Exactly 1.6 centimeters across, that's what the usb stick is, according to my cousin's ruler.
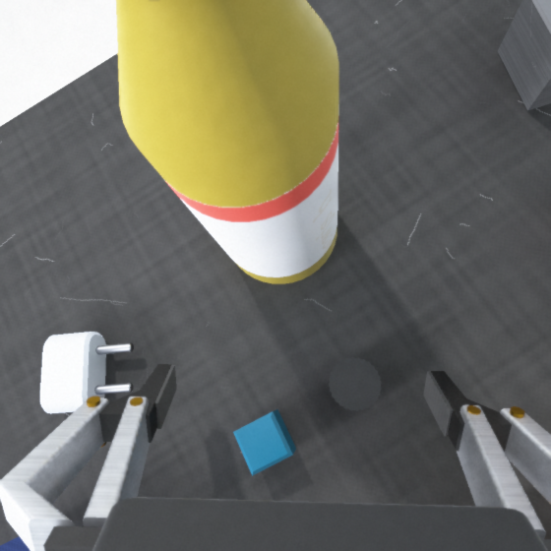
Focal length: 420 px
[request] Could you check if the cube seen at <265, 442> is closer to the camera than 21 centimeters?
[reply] yes
